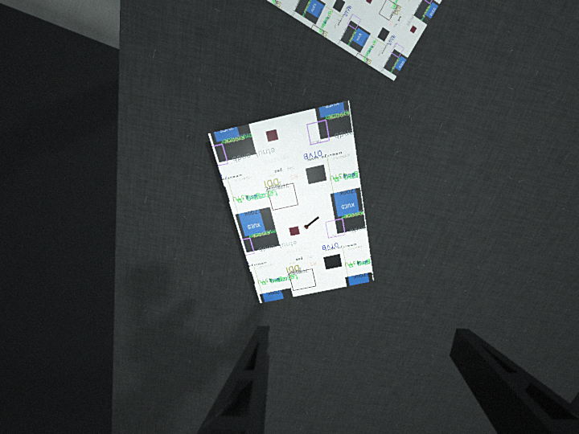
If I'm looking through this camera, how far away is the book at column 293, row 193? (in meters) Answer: 0.328 m.
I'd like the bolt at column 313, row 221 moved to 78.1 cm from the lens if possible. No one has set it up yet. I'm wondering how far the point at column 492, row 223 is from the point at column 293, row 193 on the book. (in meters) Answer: 0.268 m.
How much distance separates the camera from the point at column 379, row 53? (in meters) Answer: 0.303 m.
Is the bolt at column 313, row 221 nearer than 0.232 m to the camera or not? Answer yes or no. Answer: No.
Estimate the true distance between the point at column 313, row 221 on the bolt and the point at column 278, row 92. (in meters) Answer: 0.15 m.
